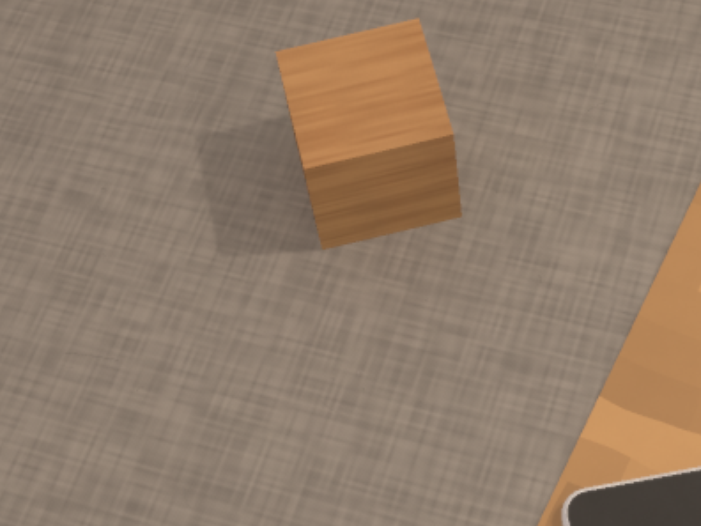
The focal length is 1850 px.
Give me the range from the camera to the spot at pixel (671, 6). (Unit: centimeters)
about 80.3 cm
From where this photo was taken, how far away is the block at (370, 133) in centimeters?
about 71.2 cm
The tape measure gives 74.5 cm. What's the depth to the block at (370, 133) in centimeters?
74.5 cm
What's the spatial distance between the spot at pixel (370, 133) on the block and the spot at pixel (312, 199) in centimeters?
about 3.8 cm
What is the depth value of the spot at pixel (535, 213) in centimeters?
about 79 cm
